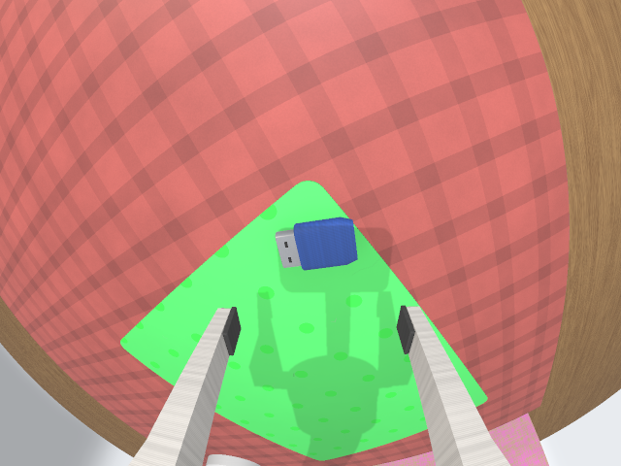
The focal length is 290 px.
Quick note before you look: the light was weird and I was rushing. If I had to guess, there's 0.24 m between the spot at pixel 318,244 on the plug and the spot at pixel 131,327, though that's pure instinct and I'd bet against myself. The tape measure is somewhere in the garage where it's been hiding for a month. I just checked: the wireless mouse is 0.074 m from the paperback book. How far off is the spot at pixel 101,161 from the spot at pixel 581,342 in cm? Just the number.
255.3

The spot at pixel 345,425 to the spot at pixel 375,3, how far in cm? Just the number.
34

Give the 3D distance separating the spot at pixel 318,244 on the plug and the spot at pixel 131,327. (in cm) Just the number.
18.2

